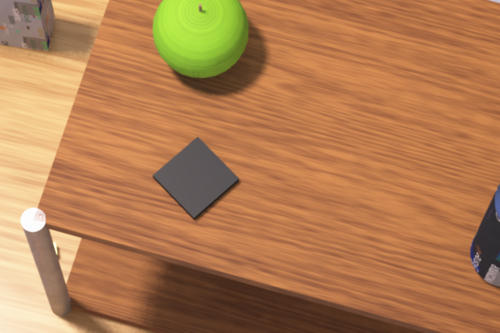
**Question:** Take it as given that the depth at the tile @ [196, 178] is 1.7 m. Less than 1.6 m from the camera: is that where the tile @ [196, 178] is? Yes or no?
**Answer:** no

